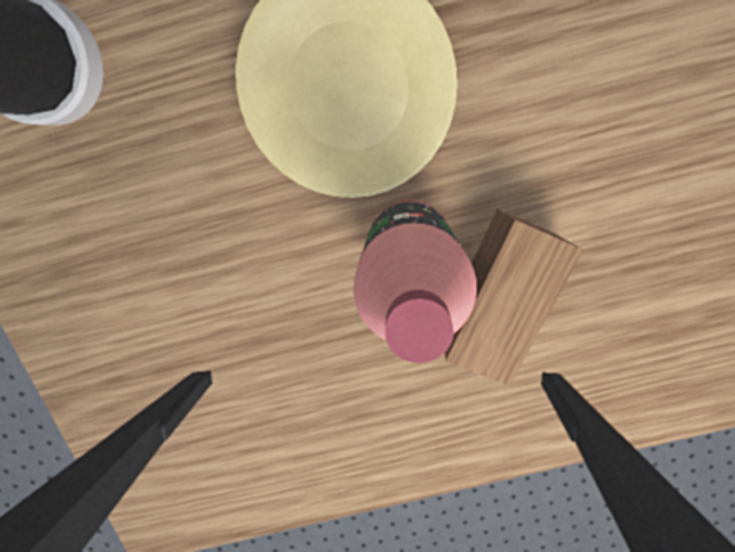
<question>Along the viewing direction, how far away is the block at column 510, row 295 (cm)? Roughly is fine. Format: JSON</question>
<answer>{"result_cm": 32}</answer>
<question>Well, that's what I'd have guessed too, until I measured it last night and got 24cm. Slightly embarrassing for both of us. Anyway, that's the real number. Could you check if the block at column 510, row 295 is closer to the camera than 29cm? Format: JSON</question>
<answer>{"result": true}</answer>
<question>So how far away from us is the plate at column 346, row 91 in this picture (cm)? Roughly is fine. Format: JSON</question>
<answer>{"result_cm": 26}</answer>
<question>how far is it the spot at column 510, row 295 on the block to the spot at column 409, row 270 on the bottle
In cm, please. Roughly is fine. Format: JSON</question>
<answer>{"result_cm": 10}</answer>
